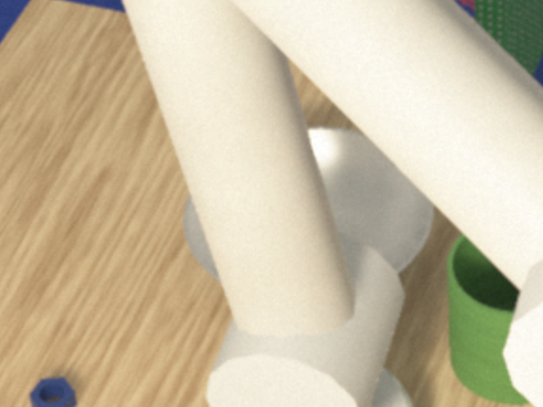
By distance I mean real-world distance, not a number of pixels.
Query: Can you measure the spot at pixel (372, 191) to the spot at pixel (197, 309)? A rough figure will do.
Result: 15 cm
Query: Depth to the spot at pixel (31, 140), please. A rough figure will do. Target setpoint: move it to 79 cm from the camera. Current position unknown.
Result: 157 cm
